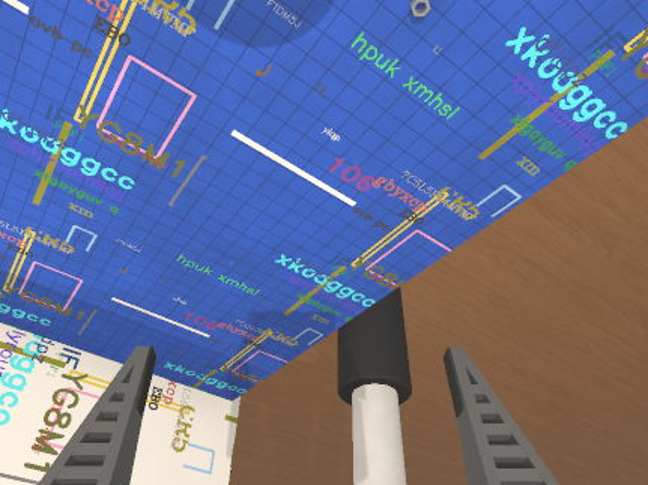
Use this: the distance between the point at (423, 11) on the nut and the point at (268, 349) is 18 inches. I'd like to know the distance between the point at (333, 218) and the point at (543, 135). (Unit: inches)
7.5 inches
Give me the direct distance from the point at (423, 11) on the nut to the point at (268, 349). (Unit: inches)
18 inches
